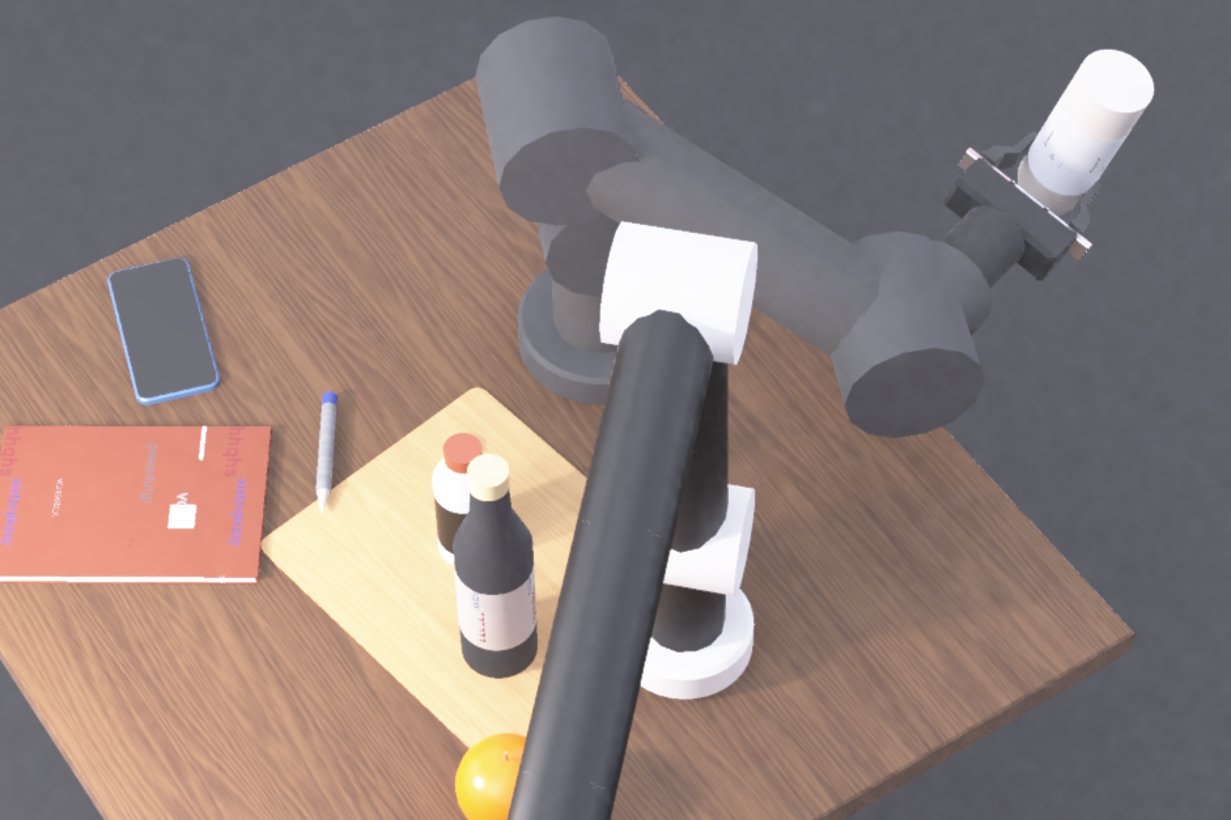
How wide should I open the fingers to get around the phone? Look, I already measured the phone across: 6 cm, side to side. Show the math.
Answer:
True span ≈ 6.0 cm (from the question)
No estimate is needed, so the answer is 6.0 cm.
